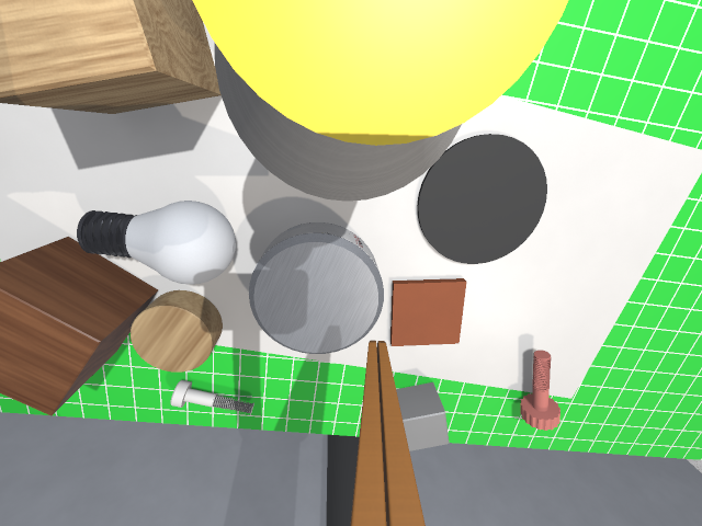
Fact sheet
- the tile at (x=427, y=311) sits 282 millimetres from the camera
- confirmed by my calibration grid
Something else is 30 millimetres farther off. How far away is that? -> 312 millimetres
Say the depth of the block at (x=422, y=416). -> Roughly 284 millimetres
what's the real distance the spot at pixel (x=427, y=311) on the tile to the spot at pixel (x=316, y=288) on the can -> Roughly 105 millimetres
